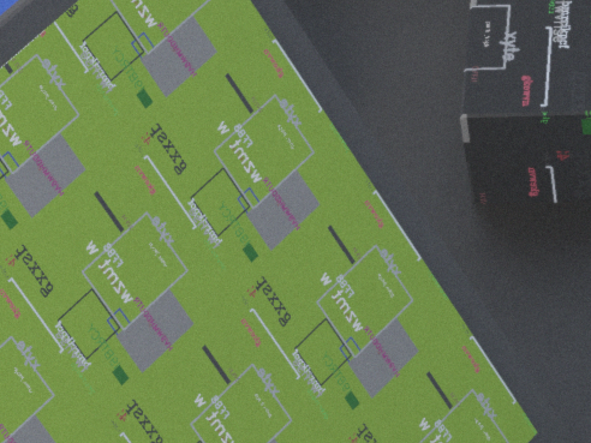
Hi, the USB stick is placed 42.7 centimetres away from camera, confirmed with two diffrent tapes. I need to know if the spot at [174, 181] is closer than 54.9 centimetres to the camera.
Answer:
No.
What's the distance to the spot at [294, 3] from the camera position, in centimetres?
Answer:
107.1 centimetres.
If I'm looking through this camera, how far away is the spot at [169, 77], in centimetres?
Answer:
84.1 centimetres.
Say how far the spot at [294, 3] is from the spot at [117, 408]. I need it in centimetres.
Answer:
27.6 centimetres.
